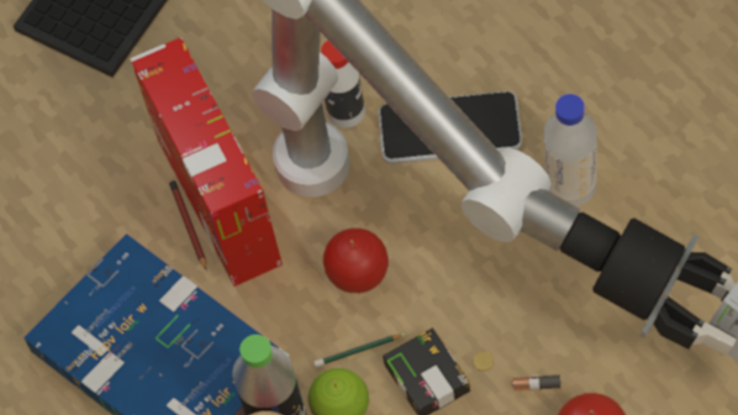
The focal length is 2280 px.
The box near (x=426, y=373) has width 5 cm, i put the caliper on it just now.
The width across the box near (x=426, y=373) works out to 5 cm.
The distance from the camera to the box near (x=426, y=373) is 186 cm.
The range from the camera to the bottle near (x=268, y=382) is 176 cm.
